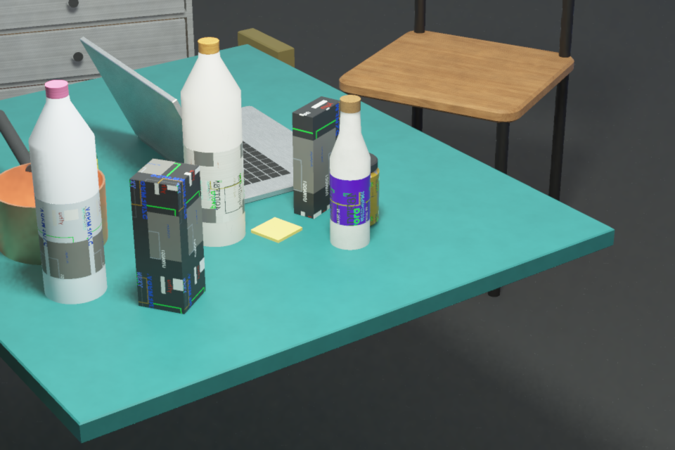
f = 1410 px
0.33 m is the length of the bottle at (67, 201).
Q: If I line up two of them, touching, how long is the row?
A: 0.66 m
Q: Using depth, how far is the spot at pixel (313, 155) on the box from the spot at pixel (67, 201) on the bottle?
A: 0.44 m
